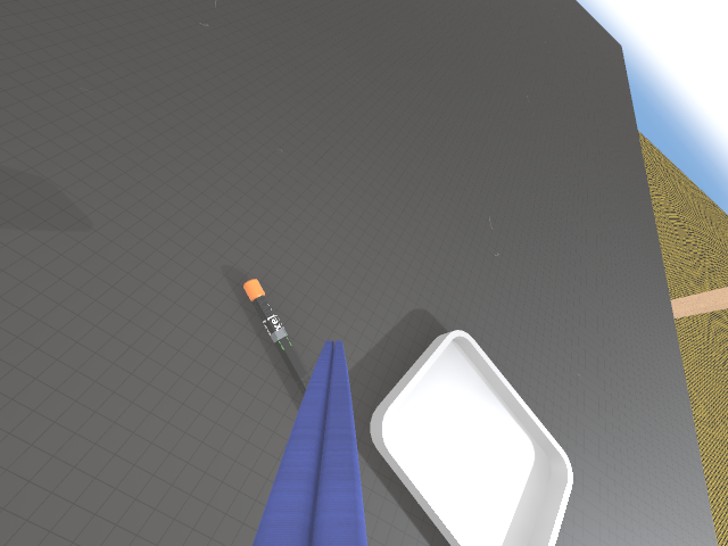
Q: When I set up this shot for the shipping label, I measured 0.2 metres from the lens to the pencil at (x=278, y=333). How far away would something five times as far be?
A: 1 metre
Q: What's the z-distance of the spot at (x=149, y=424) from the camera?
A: 0.162 metres
